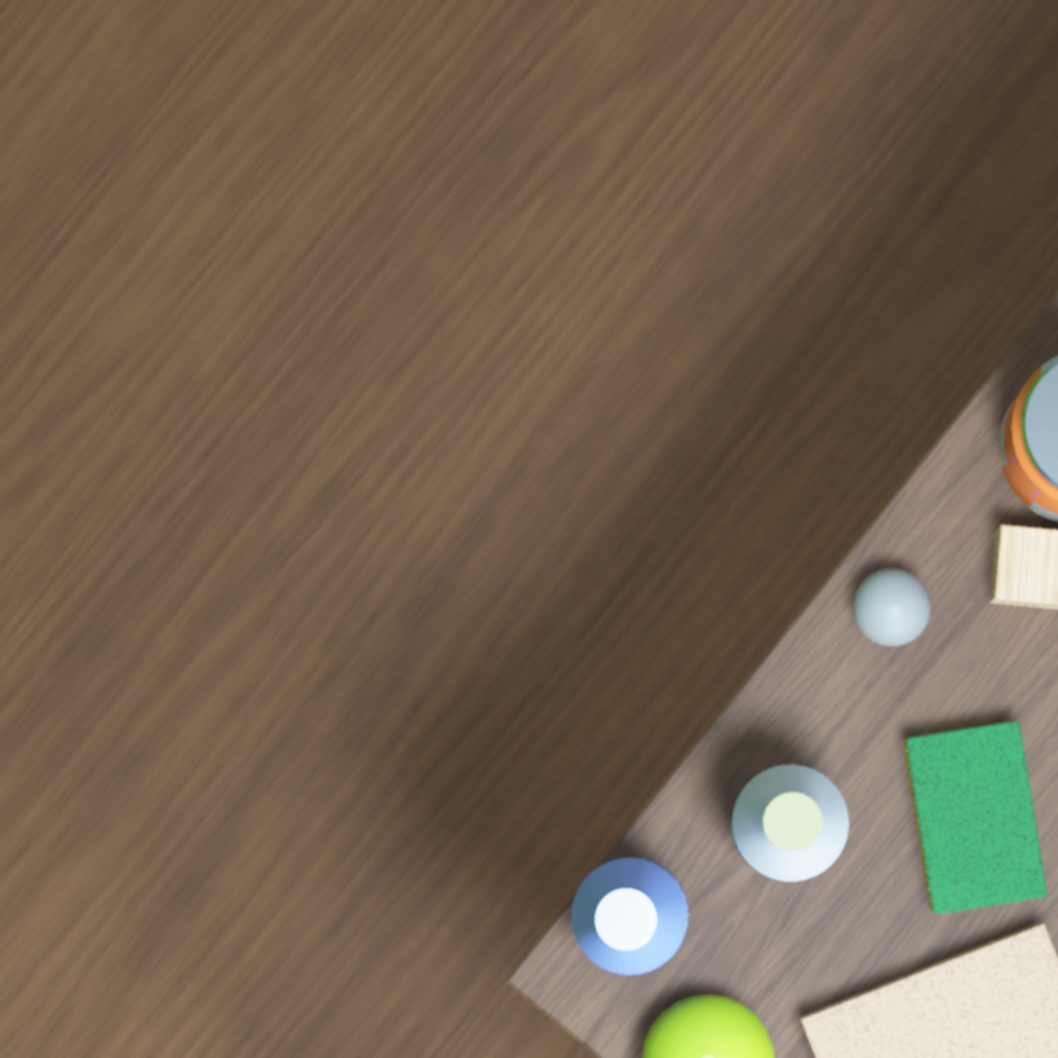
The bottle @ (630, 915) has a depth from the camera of 1.89 metres.
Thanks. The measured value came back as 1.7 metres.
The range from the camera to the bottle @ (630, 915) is 1.7 metres.
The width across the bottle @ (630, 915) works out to 0.05 metres.
